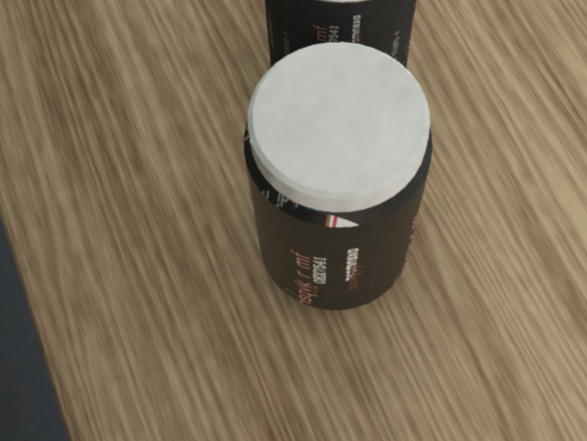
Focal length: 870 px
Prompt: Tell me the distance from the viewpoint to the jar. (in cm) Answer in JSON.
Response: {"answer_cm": 31.9}

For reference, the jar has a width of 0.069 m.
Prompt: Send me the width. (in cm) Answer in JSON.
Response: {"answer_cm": 6.9}

